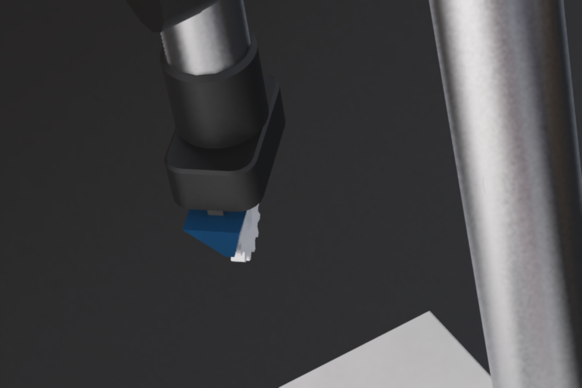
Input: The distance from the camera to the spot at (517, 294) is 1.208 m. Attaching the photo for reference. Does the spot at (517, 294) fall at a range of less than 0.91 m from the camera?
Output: no
